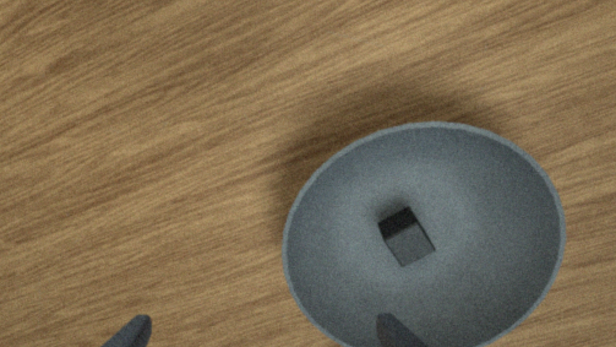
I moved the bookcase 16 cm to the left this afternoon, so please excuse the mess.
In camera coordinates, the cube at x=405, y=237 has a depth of 25.1 cm.
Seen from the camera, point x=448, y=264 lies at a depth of 28.6 cm.
